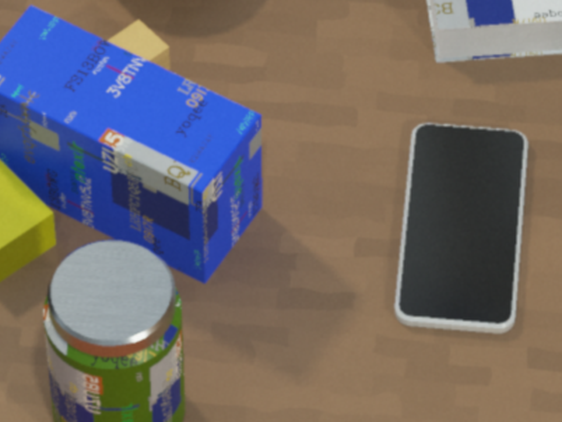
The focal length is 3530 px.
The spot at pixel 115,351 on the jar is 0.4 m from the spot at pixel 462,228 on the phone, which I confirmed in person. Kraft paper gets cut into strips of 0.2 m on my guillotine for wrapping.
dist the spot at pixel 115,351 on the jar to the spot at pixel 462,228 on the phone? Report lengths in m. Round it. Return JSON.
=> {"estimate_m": 0.4}
